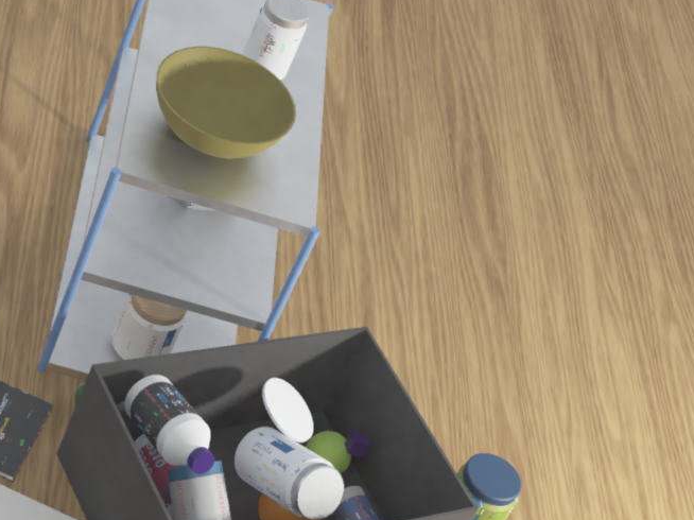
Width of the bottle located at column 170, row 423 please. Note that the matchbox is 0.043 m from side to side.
The bottle located at column 170, row 423: about 0.06 m.
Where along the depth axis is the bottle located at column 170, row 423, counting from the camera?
I'd estimate 2.28 m.
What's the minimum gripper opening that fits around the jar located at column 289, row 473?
Roughly 0.07 m.
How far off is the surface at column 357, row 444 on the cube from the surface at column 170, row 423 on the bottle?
~0.32 m
